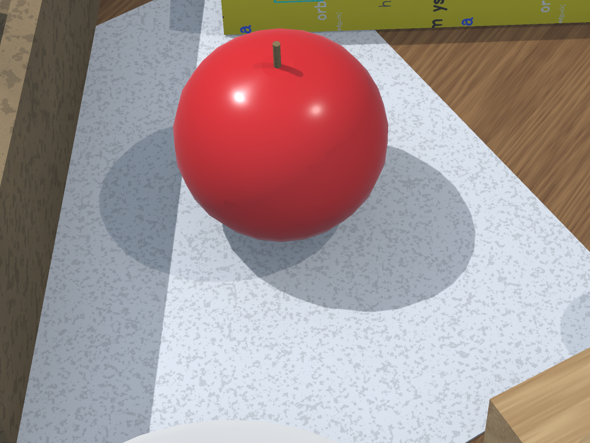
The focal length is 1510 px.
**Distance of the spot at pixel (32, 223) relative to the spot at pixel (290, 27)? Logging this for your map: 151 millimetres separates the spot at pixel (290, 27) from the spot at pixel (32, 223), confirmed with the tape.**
You said it's 151 millimetres.

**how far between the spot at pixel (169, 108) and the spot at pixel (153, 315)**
97 millimetres

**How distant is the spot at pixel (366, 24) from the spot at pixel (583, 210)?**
I get 120 millimetres.

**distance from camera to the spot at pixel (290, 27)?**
That's 603 millimetres.

